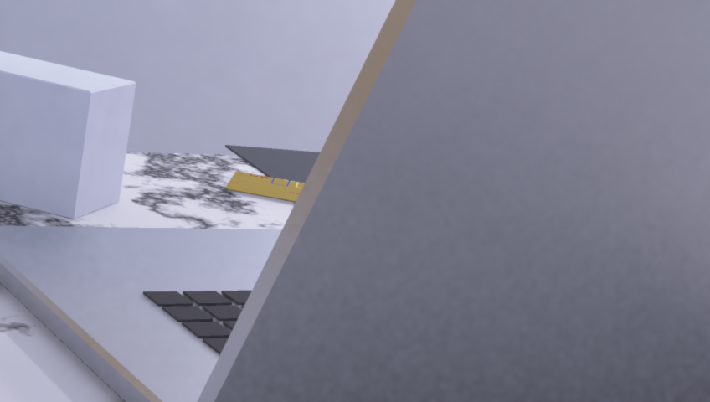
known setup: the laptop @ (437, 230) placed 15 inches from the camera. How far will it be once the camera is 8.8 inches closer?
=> 6.2 inches.
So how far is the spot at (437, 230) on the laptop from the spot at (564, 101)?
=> 1.8 inches.
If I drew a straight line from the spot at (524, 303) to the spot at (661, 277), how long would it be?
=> 1.9 inches.
